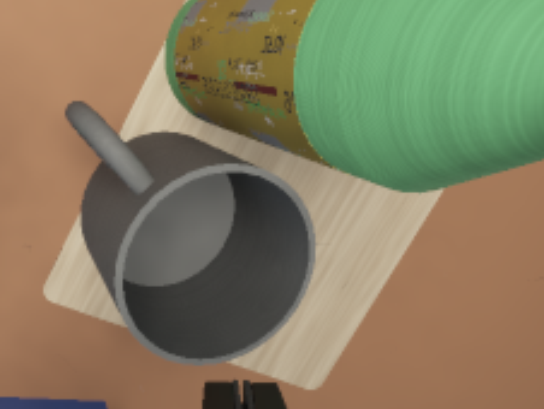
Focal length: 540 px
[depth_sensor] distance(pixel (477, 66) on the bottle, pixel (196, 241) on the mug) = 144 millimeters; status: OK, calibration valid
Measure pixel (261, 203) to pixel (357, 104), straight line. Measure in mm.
95 millimeters.
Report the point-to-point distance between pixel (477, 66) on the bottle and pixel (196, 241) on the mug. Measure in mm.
144 millimeters.
